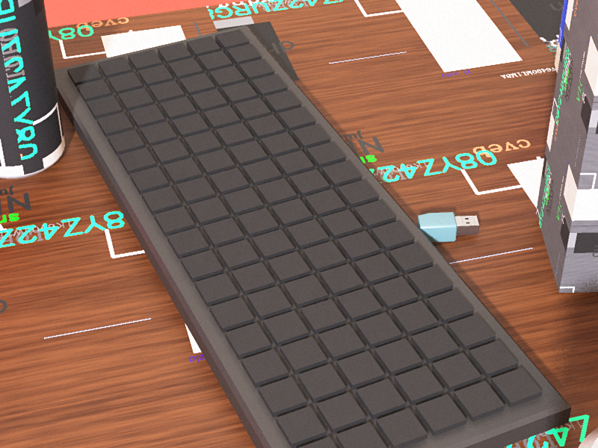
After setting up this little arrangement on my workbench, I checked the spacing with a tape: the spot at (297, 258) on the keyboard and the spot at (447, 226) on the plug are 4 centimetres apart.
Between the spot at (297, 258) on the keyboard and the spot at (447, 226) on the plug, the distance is 4 centimetres.
